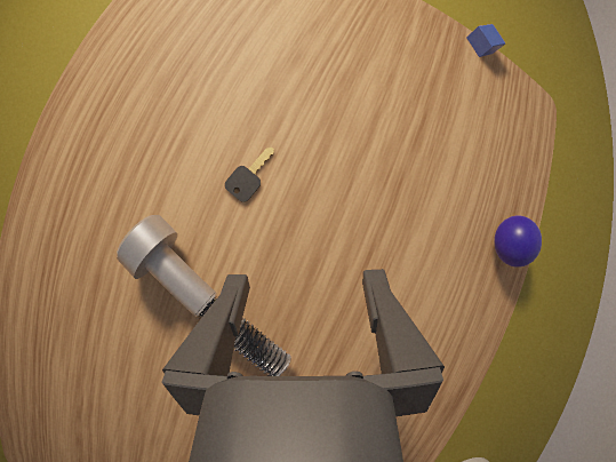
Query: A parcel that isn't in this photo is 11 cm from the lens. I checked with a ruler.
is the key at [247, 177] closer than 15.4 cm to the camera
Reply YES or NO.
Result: NO
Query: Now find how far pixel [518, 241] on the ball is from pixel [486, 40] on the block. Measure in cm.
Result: 17.3
